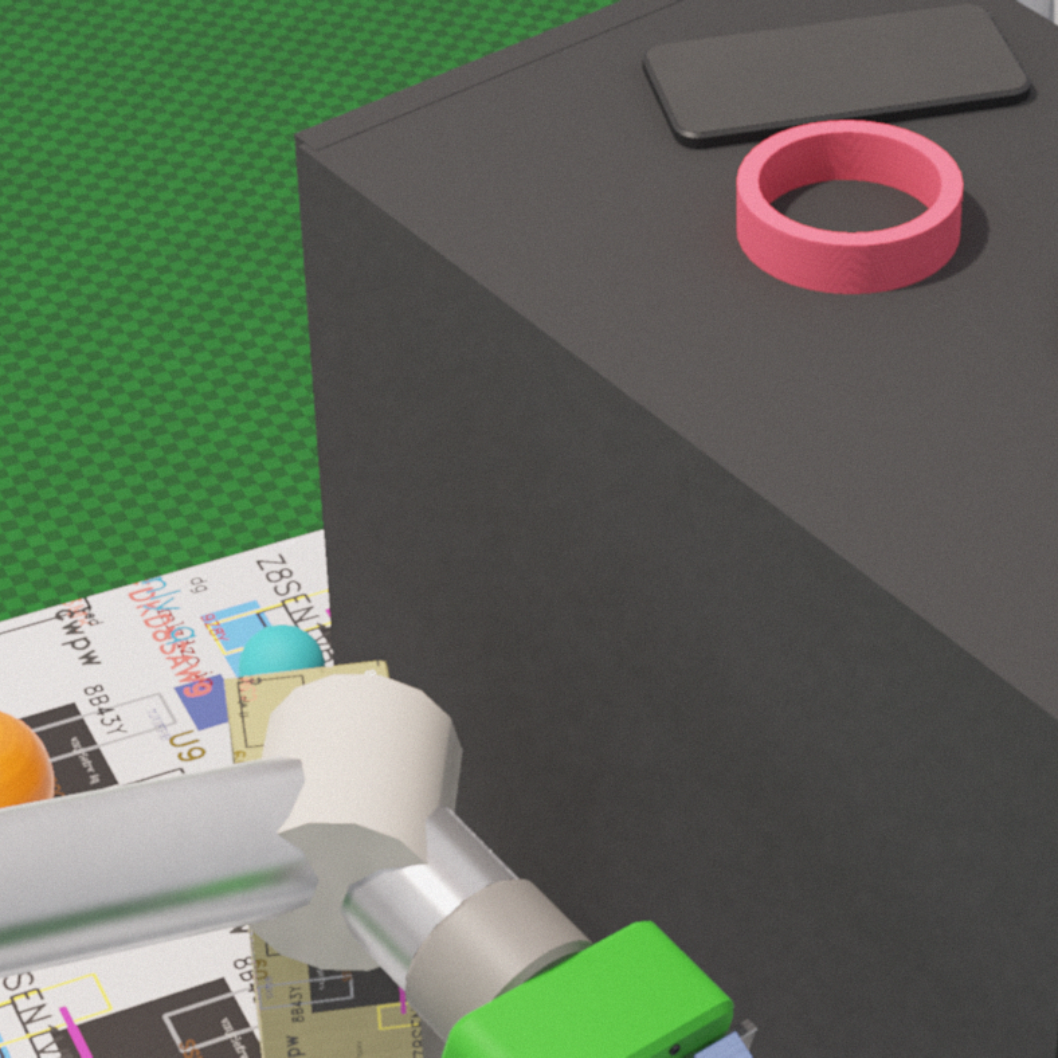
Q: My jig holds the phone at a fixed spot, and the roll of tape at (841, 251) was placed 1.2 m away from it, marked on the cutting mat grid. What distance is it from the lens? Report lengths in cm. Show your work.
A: Depth = 120.0 cm (as stated)
There's nothing to calculate: the depth is 120.0 cm.
